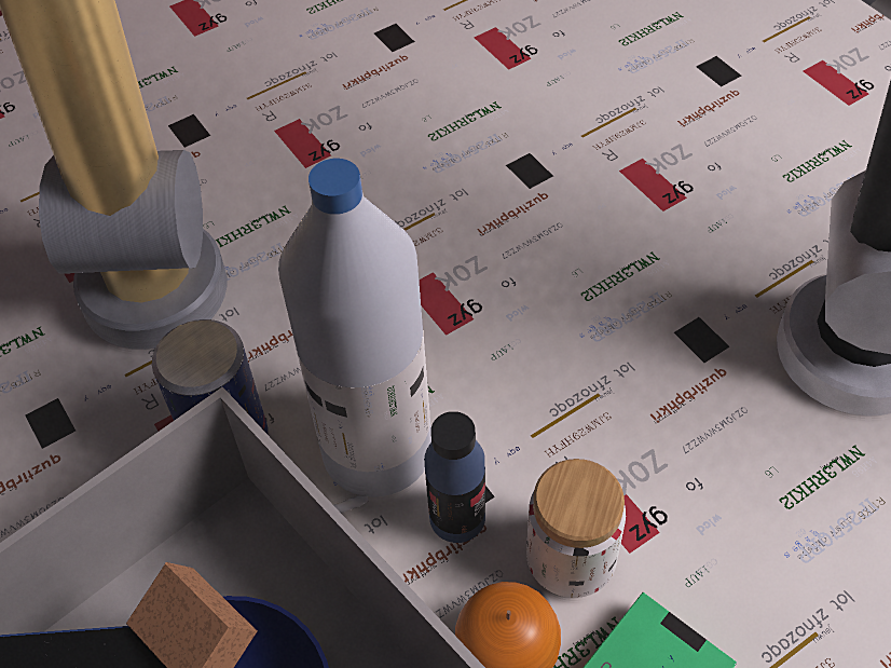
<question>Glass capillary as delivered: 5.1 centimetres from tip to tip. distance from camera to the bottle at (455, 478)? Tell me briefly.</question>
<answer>The bottle at (455, 478) sits 76.5 centimetres from the camera.</answer>
